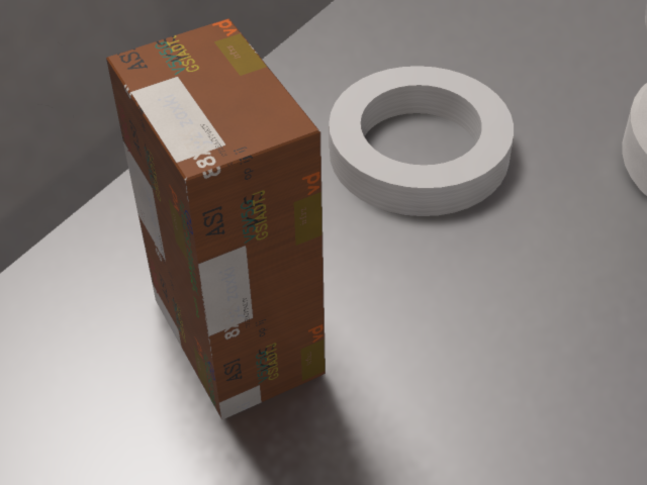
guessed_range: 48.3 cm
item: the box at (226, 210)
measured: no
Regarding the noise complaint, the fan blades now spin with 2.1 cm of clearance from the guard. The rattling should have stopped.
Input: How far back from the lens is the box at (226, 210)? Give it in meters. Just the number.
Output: 0.444
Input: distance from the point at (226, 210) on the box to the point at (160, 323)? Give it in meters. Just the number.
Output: 0.166
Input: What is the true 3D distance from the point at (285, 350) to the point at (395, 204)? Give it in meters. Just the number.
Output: 0.147
